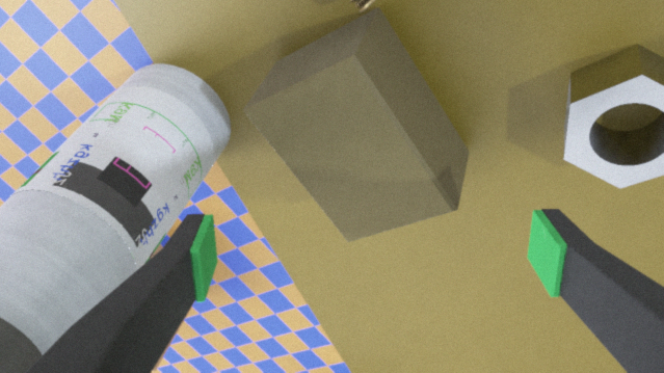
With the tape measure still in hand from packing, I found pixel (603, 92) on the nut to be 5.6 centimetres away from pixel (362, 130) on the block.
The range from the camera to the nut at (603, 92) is 14.4 centimetres.
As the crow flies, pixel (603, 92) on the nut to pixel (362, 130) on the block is 5.6 centimetres.
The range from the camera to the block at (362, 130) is 15.4 centimetres.
